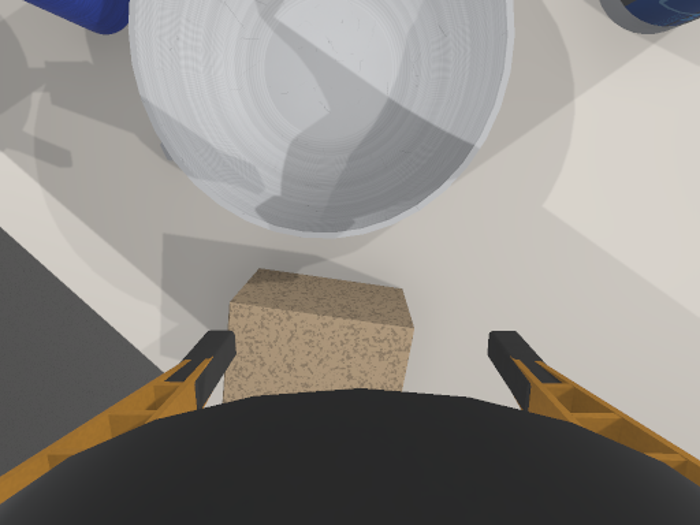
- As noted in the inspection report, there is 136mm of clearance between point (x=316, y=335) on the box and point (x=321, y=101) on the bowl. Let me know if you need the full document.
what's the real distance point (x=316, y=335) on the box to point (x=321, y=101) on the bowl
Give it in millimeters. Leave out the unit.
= 136
